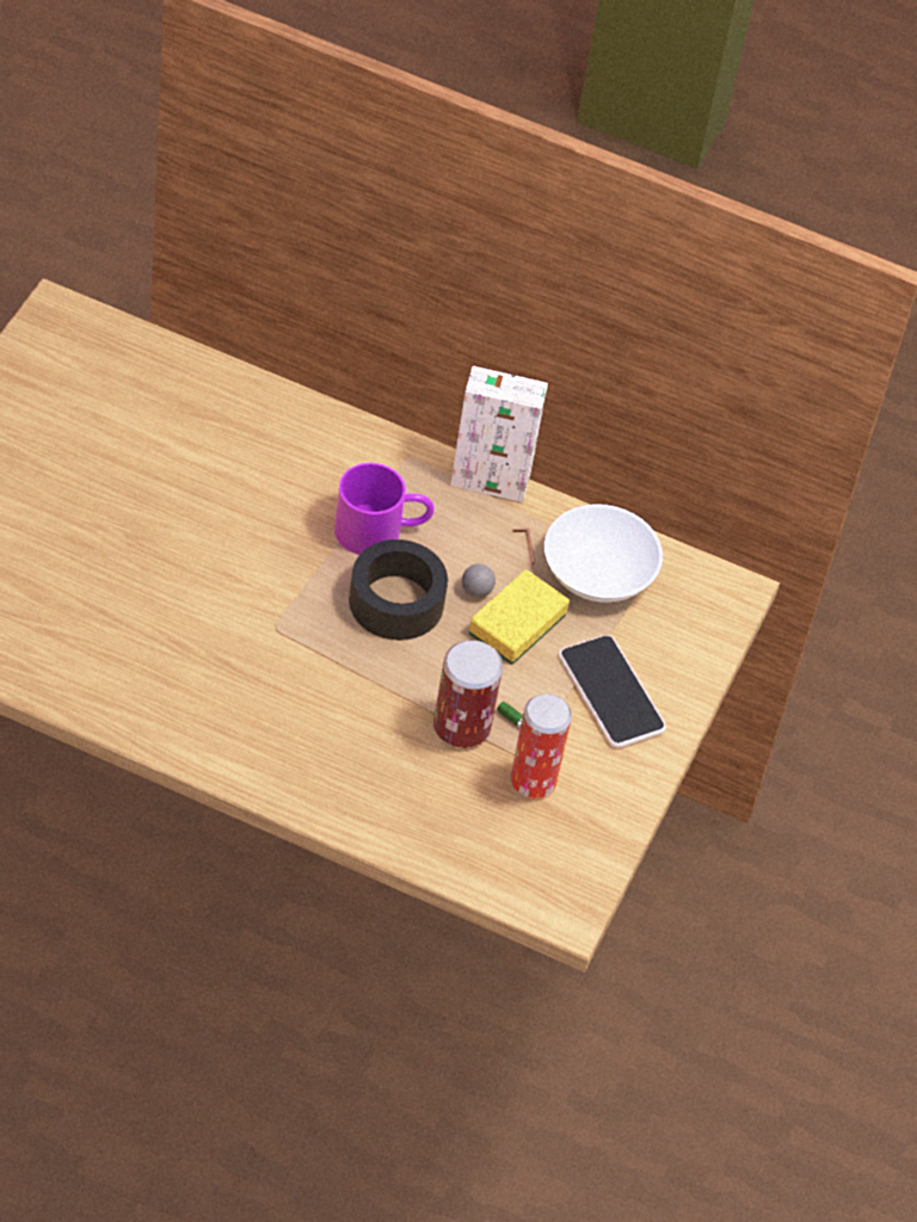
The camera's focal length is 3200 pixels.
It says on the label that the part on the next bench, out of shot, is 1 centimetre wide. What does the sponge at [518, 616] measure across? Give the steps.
Depth ~ 368.4 cm
Endpoints: (498, 594), (539, 639)
Span in pixels = sqrt((539 - 498)**2 + (639 - 594)**2) = 61 px
Real span = depth * span in pixels / focal length = 368.4 * 61 / 3200 = 7.0 cm
